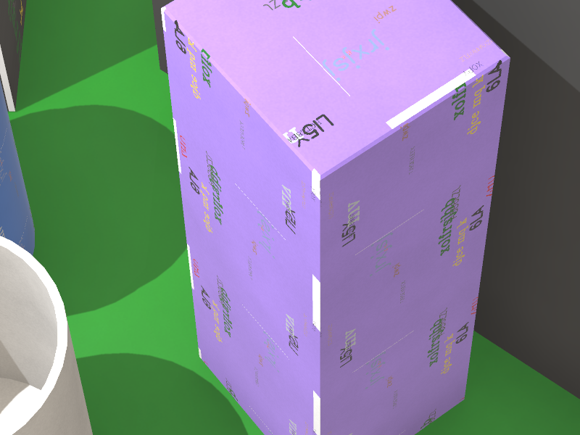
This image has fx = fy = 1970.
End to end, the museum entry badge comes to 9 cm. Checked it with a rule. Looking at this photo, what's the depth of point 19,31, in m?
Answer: 0.787
